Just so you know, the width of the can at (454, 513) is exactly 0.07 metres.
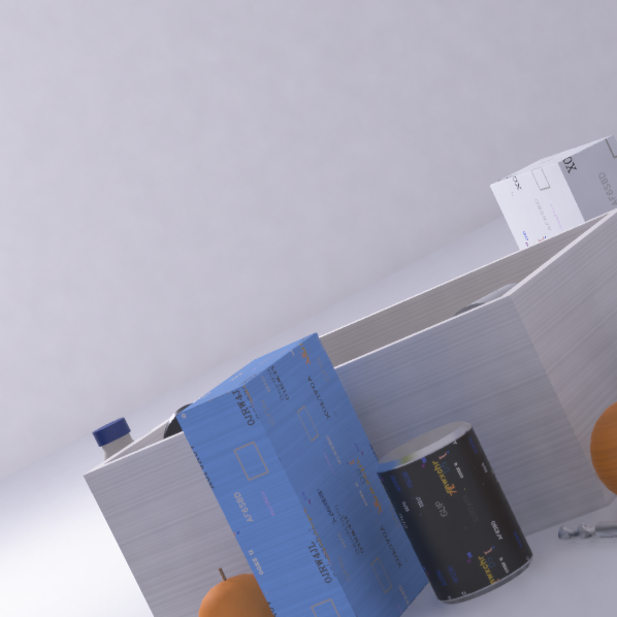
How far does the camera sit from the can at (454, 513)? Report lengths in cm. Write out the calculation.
True size: about 7.0 cm (from the question)
Opposite edges: (408, 536), (502, 490)
Apparent size = sqrt((502 - 408)^2 + (536 - 490)^2) = 105 px
Focal length: about 2410 px
Depth = focal length * true size / apparent size = 2410 * 7.0 / 105 = 160.7 cm
